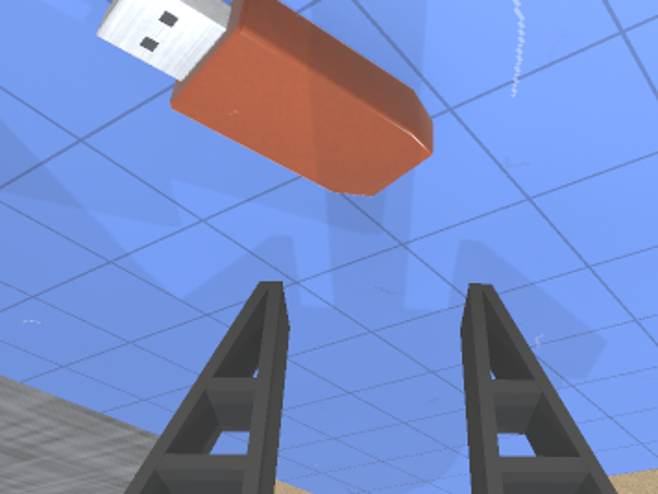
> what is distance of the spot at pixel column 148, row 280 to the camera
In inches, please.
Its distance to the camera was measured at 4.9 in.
Depth: 4.9 in.
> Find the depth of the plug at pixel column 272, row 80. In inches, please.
The camera is 2.9 in from the plug at pixel column 272, row 80.
